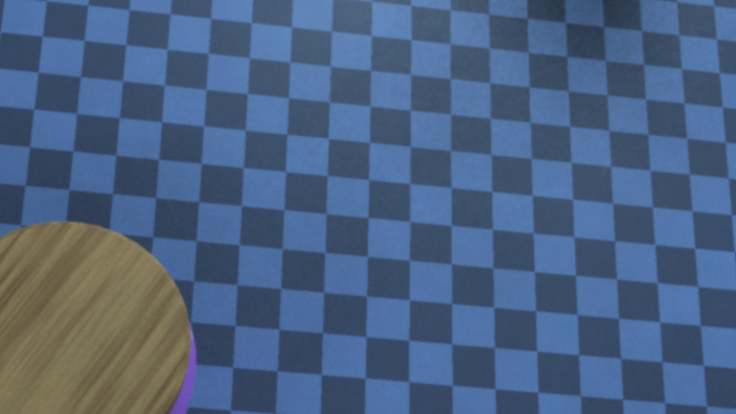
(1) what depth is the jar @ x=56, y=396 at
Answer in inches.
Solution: about 21.2 inches
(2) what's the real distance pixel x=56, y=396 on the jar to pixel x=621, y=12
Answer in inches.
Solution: about 14.6 inches
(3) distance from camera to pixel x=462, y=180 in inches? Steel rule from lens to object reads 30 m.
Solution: Roughly 30 inches. The 30 m figure must have the wrong number or unit.
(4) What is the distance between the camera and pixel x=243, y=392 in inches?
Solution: about 27.7 inches
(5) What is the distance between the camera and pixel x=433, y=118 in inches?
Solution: about 30.4 inches
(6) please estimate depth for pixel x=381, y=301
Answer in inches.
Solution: about 28.7 inches
